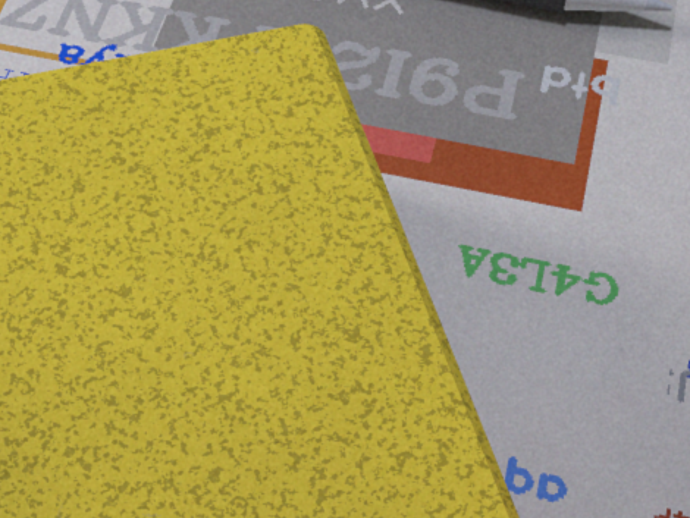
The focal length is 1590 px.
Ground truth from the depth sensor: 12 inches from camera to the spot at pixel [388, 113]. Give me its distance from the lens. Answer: That's given as 12 inches.
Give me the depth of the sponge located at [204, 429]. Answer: That's 8.5 inches.
